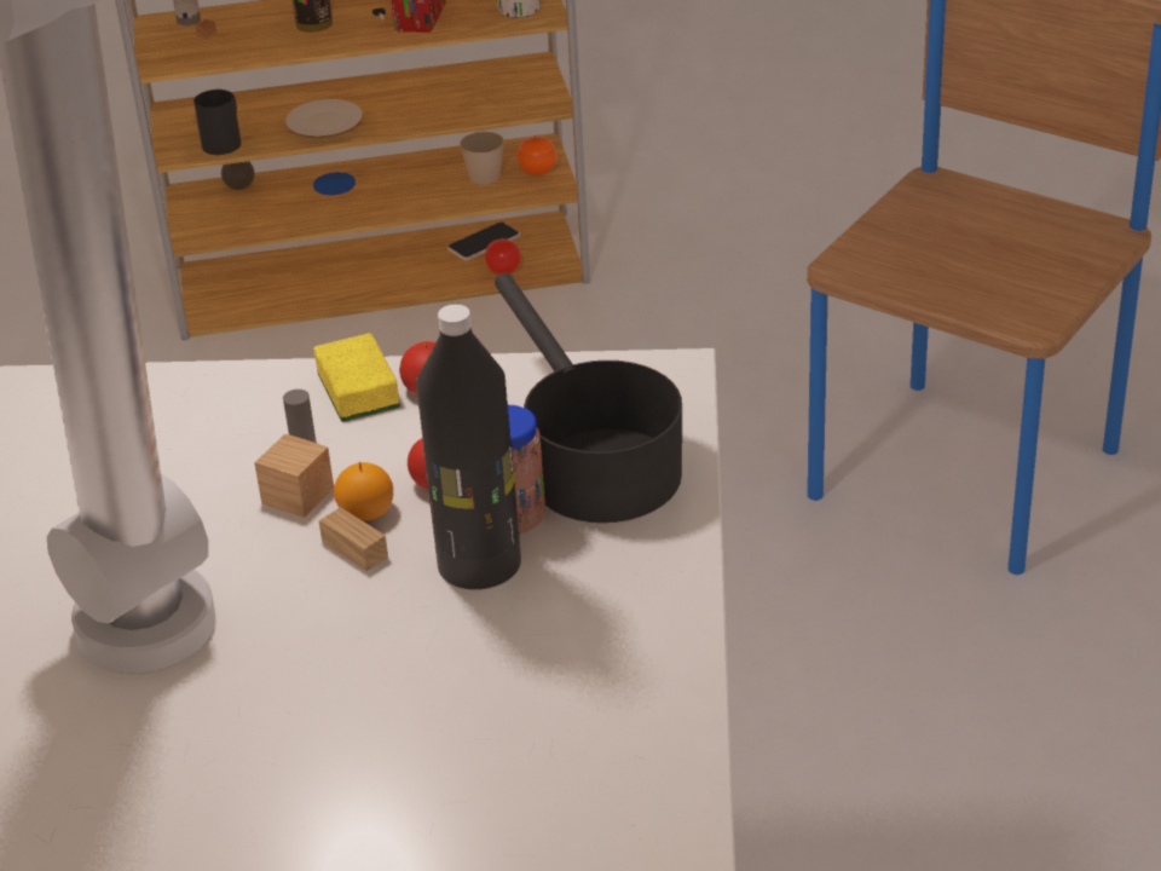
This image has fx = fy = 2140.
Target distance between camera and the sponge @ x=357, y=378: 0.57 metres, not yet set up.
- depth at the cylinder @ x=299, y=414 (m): 2.37
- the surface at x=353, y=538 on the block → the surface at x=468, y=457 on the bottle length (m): 0.2
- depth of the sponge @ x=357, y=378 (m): 2.45
